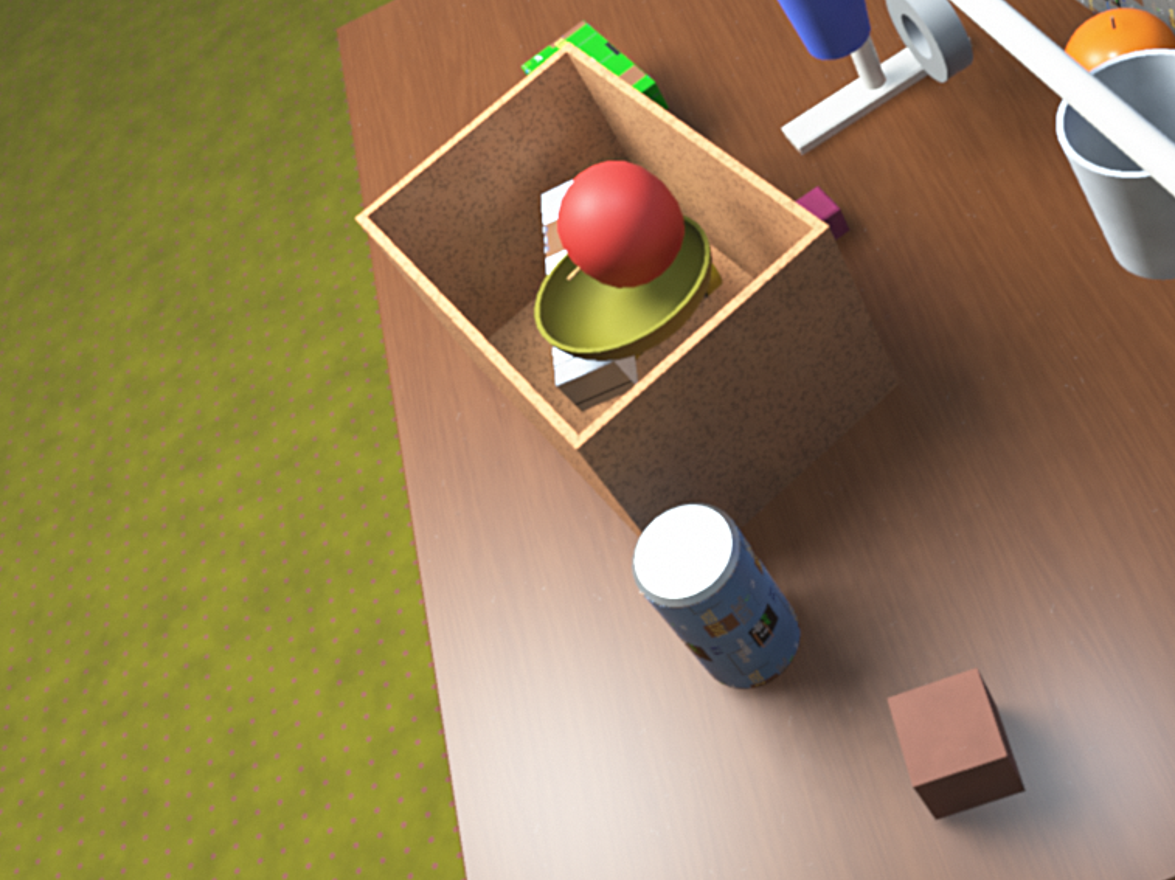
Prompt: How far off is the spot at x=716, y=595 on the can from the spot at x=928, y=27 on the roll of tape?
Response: About 355 mm, straight-line.

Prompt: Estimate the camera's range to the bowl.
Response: The depth is 1004 mm.

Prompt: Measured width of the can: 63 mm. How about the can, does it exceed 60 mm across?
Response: Yes.

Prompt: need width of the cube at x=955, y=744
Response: 55 mm

